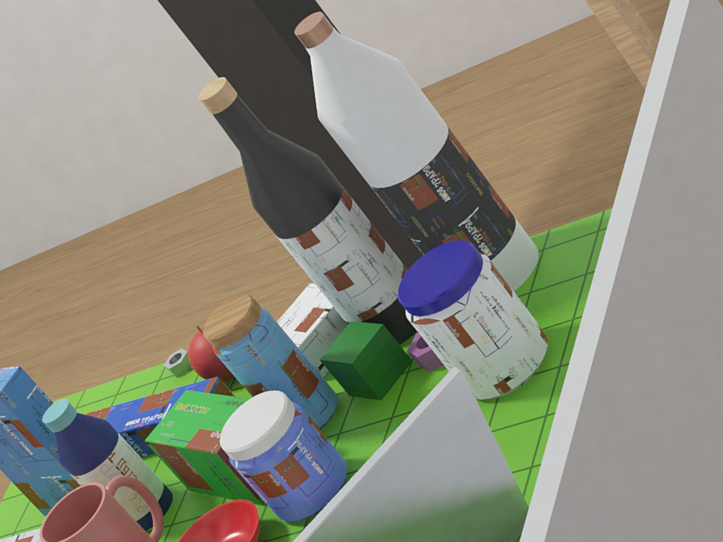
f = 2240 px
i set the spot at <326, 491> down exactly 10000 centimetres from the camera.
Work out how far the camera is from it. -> 10000 centimetres can't be right. It looks like about 195 centimetres.
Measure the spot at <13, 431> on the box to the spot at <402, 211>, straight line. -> 45 centimetres.
